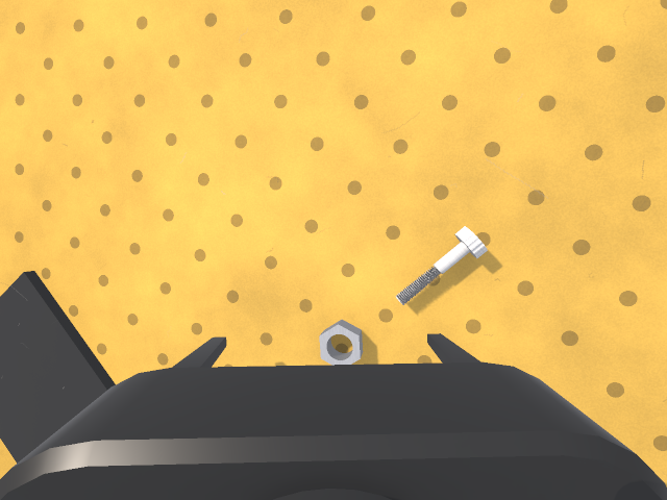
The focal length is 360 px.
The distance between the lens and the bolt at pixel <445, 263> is 6.3 inches.
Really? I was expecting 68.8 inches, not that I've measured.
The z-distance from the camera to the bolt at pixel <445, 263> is 6.3 inches.
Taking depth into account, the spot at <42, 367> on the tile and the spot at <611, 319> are 11.9 inches apart.
